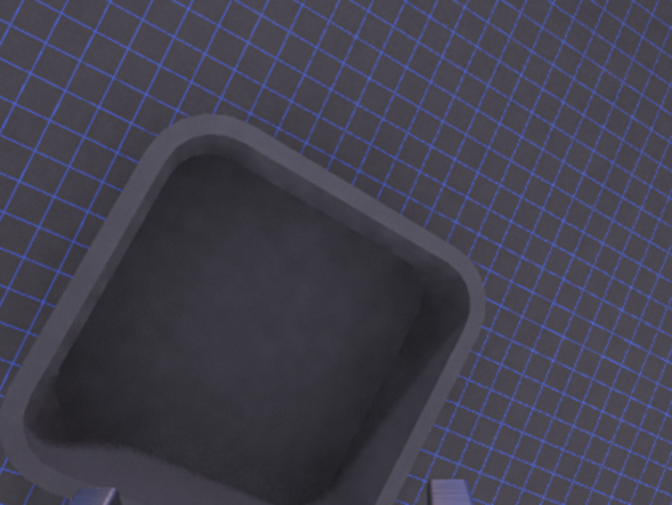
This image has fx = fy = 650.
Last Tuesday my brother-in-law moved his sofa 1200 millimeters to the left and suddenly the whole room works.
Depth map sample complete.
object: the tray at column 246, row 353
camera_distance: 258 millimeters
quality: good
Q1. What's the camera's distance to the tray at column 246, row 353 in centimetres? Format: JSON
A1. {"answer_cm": 25.8}

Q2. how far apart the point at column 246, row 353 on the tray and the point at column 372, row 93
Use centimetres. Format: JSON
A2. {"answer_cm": 11.8}

